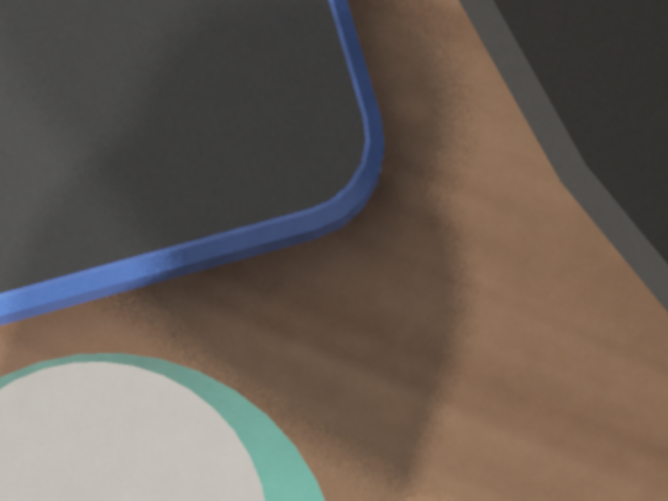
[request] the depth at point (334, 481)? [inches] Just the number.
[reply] 22.4
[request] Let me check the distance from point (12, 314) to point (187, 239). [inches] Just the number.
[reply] 0.8
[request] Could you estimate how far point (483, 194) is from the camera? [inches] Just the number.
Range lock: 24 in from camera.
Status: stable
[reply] 24
